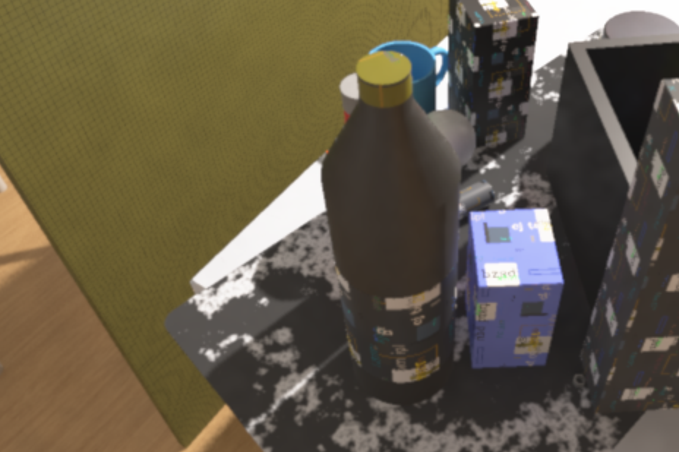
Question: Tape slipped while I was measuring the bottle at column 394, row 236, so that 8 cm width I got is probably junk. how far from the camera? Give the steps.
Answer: Actual size ≈ 8.2 cm
Edge pixels: (329, 228), (458, 228)
Size in pixels = 458 − 329 = 129 px
Focal length ≈ 690 px
Depth = focal length × actual size ÷ size in pixels = 690 × 8.2 ÷ 129 = 43.9 cm
